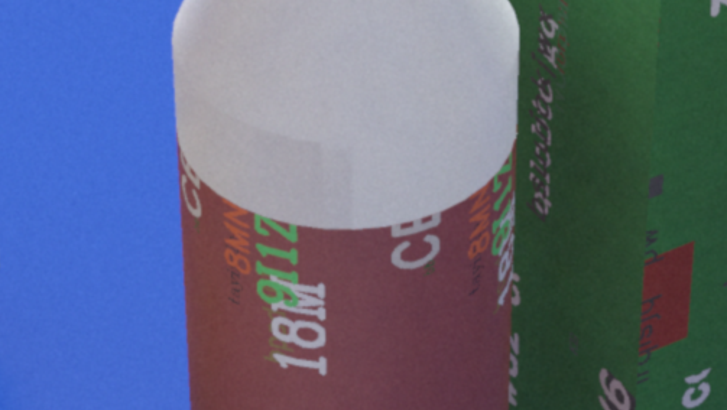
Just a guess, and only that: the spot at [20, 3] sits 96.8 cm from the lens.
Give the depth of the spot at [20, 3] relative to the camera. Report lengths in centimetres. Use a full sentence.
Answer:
The spot at [20, 3] is at a depth of 96.4 centimeters.
